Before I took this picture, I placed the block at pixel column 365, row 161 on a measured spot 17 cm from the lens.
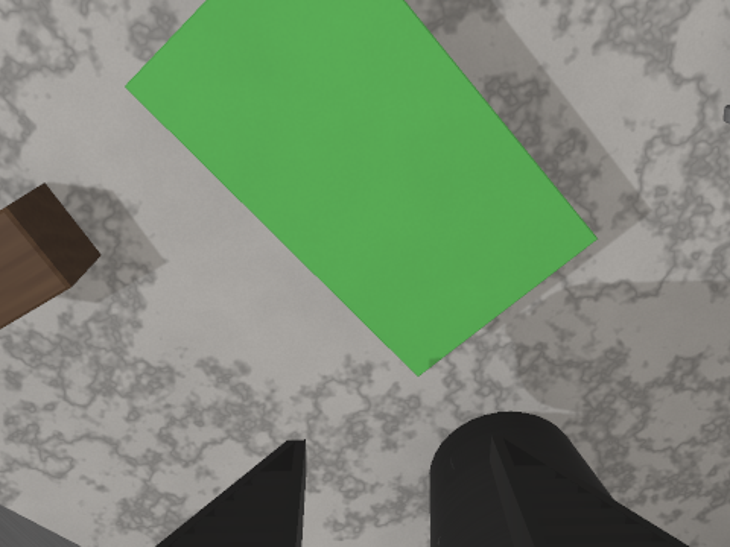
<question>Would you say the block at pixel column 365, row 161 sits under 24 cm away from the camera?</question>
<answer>Yep</answer>
